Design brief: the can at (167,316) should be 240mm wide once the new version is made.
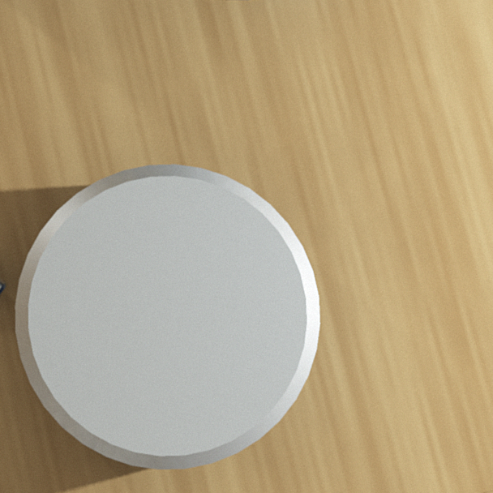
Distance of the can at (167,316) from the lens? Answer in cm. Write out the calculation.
Actual size: about 8.4 cm
Edge pixels: (15, 317), (319, 317)
Size in the image = 319 - 15 = 304 px
Focal length: about 1130 px
Distance from the camera = focal length * actual size / size in the image = 1130 * 8.4 / 304 = 31.2 cm
